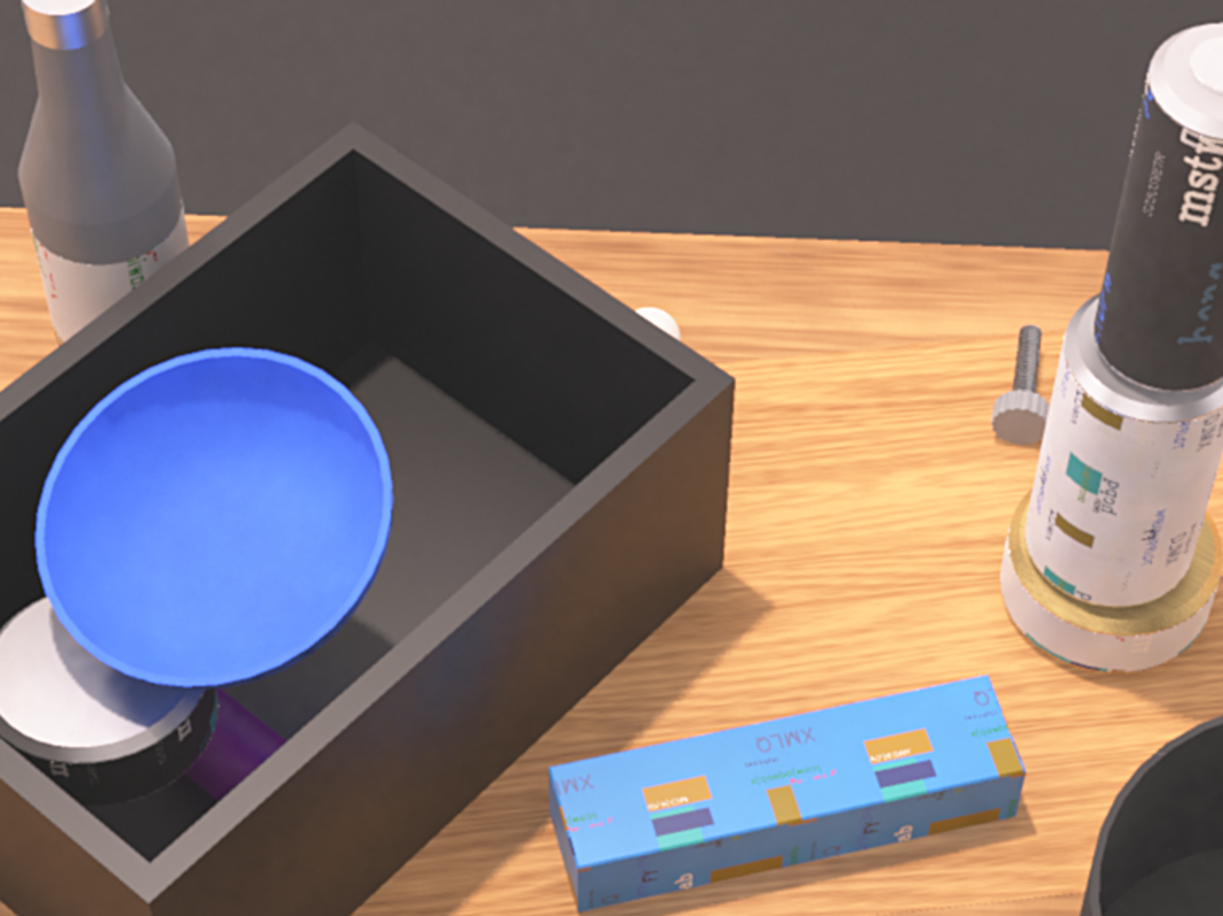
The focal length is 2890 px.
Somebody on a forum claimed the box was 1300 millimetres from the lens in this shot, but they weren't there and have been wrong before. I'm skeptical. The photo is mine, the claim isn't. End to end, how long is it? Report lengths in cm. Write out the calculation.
Depth ≈ 108.0 cm
Edges: (557, 841), (1014, 741)
Span in the image = √((1014 - 557)² + (841 - 741)²) = 468 px
Actual span = depth × span in the image / focal length = 108.0 × 468 / 2890 = 17.5 cm
